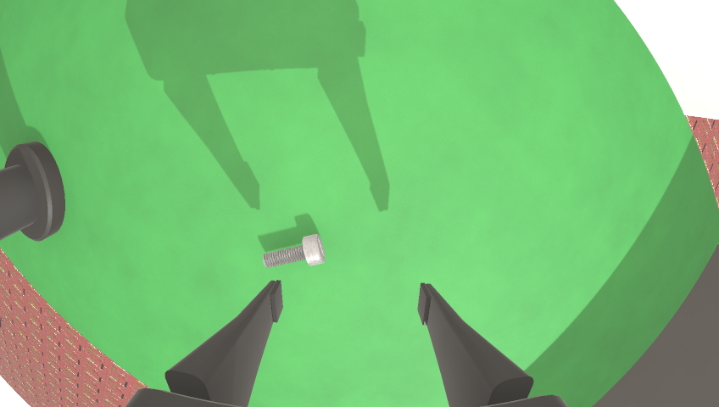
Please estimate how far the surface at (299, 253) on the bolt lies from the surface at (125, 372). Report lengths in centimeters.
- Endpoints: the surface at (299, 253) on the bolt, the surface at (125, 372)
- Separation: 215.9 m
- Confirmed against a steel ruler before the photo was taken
About 215.9 cm, going by the photo. Is 215.9 m a typo?
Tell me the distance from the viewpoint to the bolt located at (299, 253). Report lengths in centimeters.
19.5 cm
